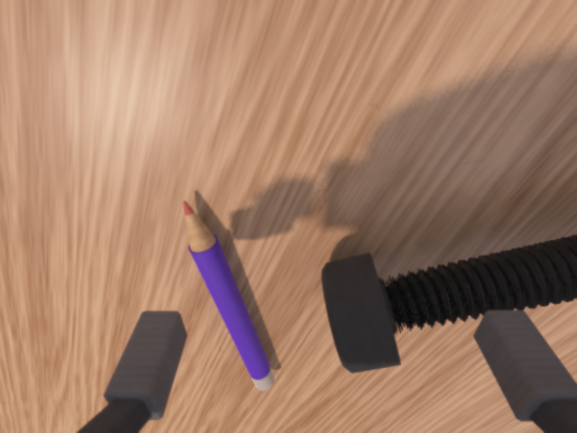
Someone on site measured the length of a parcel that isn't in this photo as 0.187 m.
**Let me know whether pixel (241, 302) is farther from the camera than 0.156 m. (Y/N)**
N.

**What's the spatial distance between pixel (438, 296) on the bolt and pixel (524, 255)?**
0.029 m.

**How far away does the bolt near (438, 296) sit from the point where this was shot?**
0.103 m.

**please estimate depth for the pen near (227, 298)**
0.123 m.

